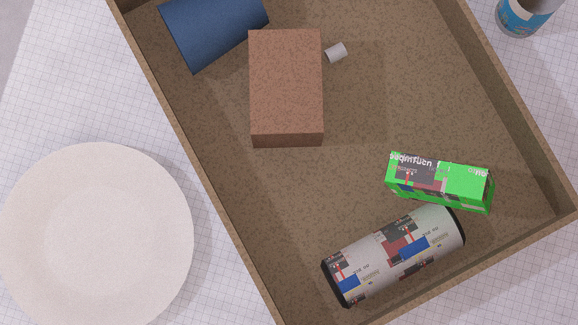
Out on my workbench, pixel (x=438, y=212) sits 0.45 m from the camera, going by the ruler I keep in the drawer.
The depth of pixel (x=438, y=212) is 0.45 m.
